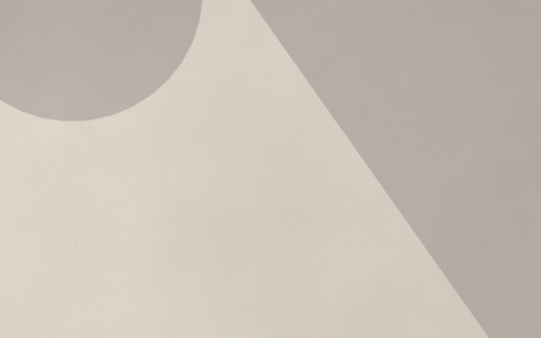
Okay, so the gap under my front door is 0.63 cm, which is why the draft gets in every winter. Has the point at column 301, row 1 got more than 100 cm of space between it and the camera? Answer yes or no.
No.

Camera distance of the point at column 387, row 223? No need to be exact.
About 65 cm.

